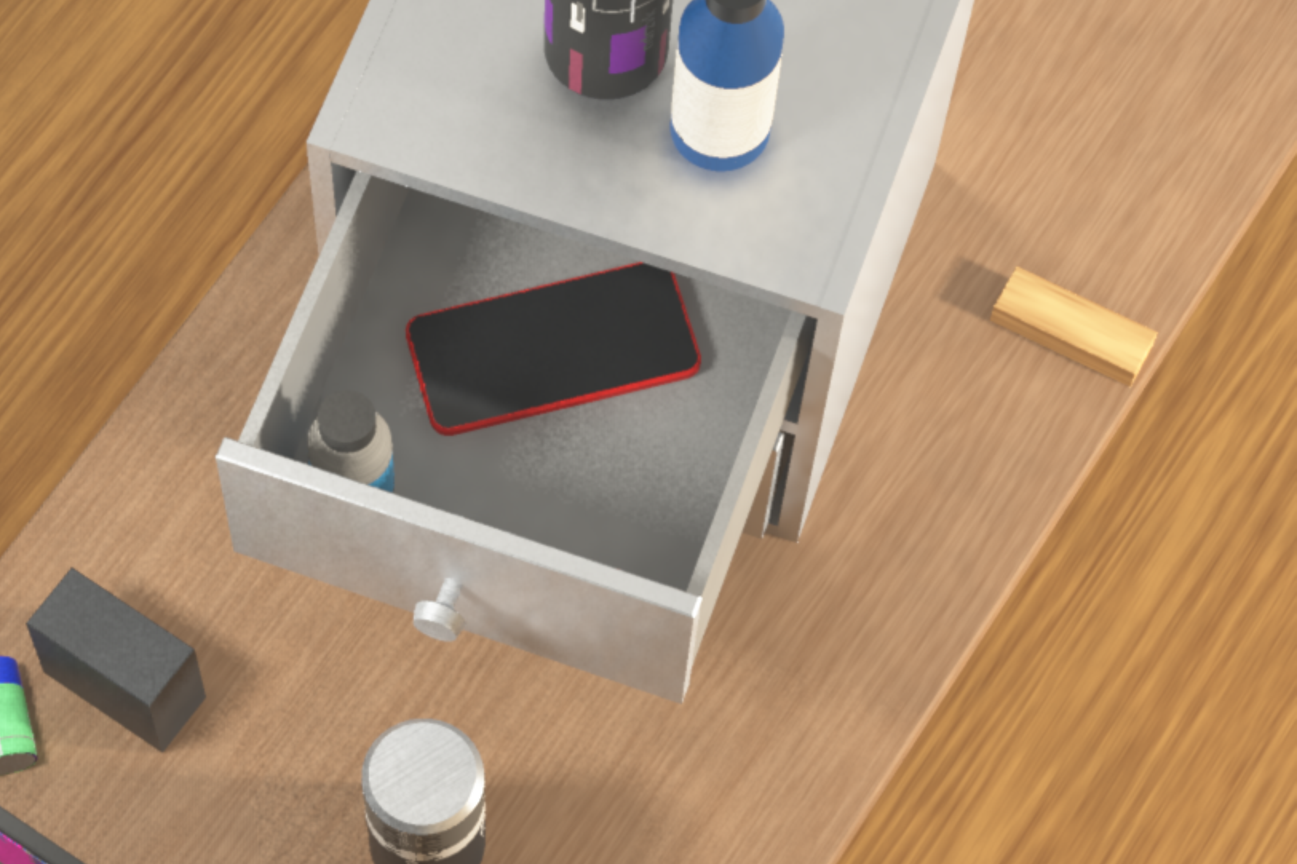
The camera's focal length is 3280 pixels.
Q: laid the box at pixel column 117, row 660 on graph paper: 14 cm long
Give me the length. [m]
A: 0.14 m.
